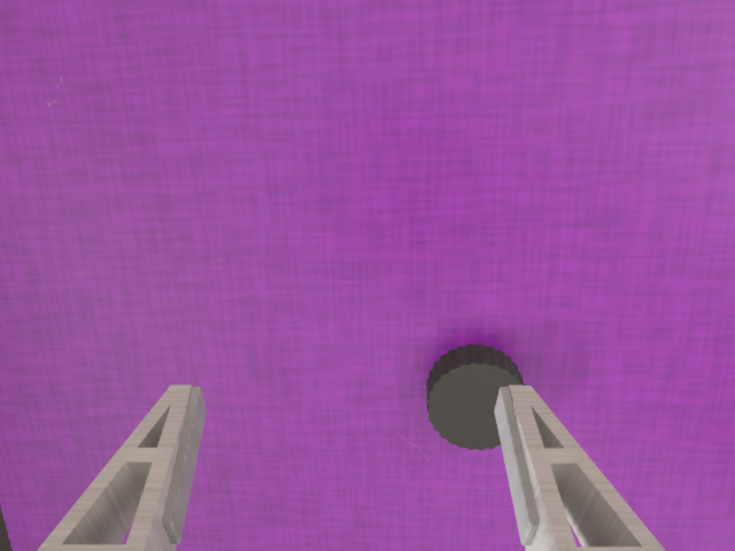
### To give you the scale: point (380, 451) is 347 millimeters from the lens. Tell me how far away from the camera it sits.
347 millimeters

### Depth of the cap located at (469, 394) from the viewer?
309 millimeters

